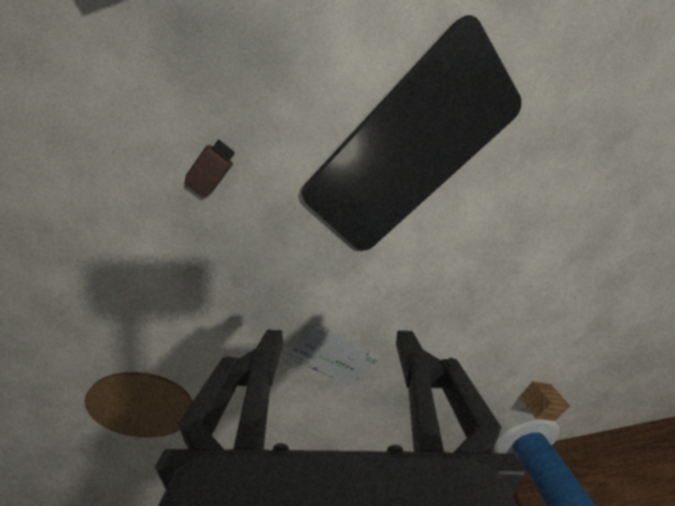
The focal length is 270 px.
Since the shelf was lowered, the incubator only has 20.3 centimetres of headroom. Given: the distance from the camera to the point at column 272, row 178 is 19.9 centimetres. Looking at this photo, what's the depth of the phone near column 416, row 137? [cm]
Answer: The depth of the phone near column 416, row 137 is 18.8 centimetres.
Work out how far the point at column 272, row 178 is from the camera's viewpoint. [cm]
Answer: The depth of the point at column 272, row 178 is 19.9 centimetres.
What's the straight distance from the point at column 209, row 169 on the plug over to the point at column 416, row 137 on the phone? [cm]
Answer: The direct distance between the point at column 209, row 169 on the plug and the point at column 416, row 137 on the phone works out to 14.3 centimetres.
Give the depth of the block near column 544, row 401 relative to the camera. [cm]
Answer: Relative to the camera, the block near column 544, row 401 sits at a depth of 32.1 centimetres.
